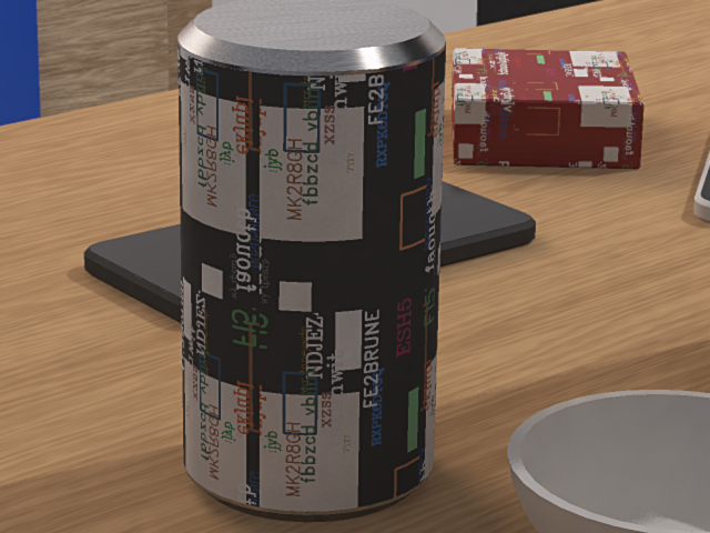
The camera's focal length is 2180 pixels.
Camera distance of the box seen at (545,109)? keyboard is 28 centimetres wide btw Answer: Roughly 83 centimetres.
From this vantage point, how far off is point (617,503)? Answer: Roughly 54.7 centimetres.
